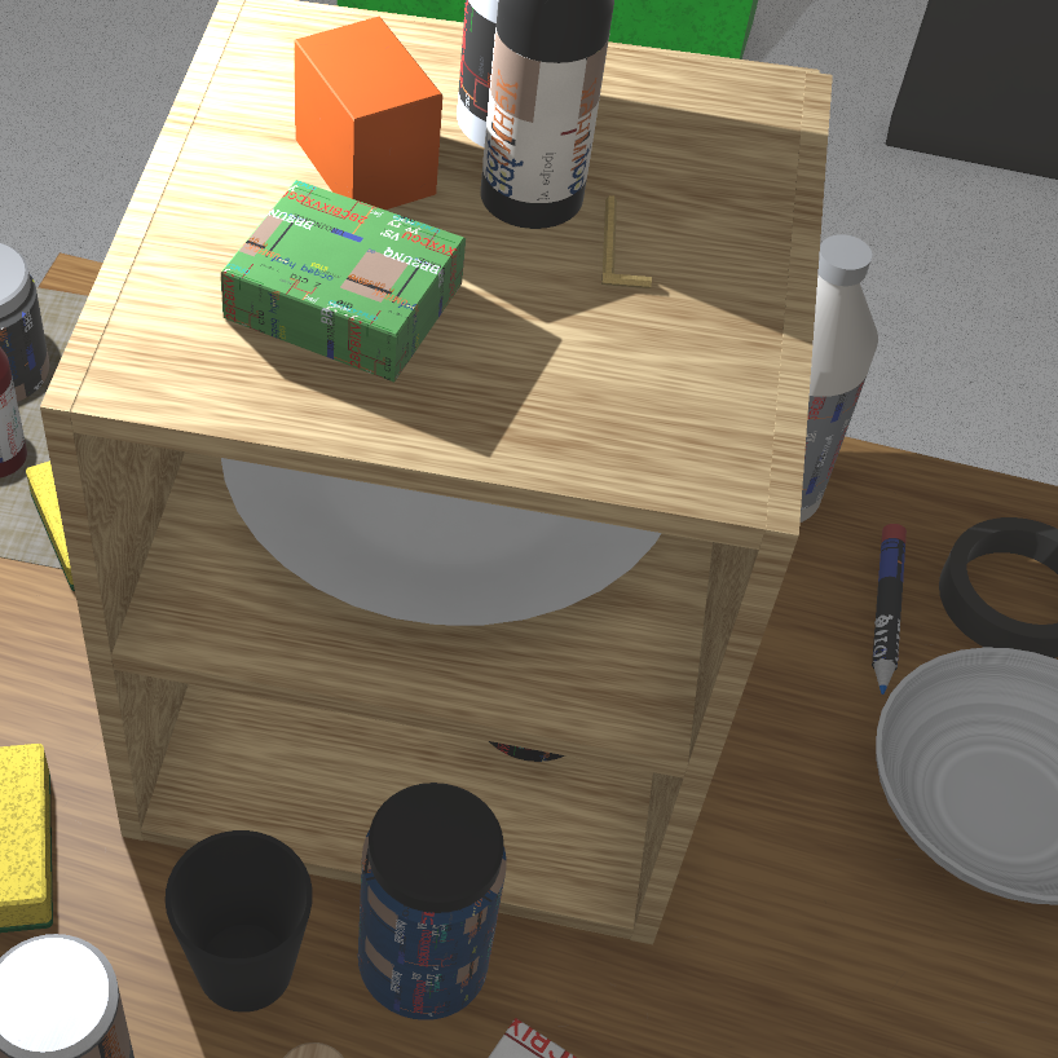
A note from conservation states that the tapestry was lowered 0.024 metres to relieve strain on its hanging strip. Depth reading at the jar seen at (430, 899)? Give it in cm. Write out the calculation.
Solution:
True size: about 6.8 cm
Opposite edges: (362, 896), (498, 906)
Size in pixels = sqrt((498 - 362)^2 + (906 - 896)^2) = 136 px
Focal length: about 1710 px
Distance = focal length * true size / size in pixels = 1710 * 6.8 / 136 = 85.5 cm
